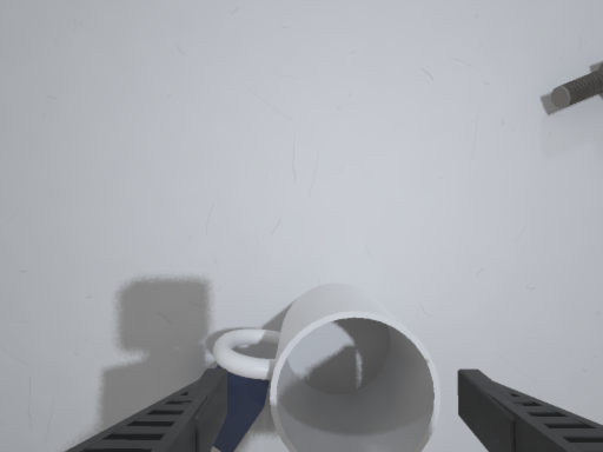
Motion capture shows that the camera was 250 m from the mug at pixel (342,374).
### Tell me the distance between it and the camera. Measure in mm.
I think there's been a mix-up: it looks like 248 millimetres, not 250 m.

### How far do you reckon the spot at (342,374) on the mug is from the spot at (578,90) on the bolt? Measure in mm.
~254 millimetres

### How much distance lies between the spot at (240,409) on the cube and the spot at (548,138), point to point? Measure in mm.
~283 millimetres

